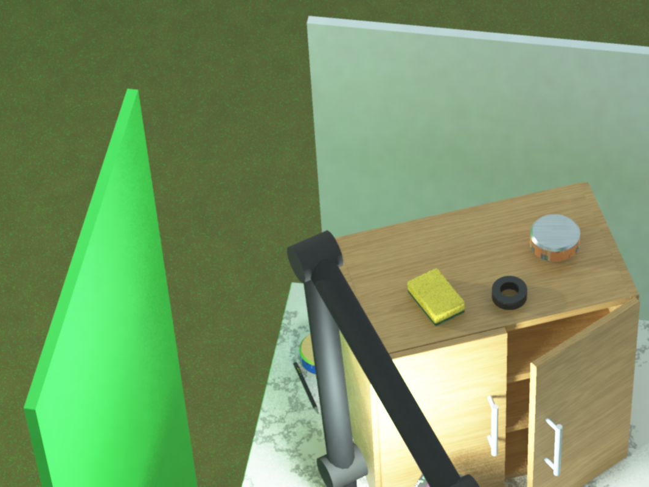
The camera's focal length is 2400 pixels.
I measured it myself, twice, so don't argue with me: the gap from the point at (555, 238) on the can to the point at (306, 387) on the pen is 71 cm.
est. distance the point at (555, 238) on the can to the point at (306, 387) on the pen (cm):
71
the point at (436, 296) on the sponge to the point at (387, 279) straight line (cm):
12
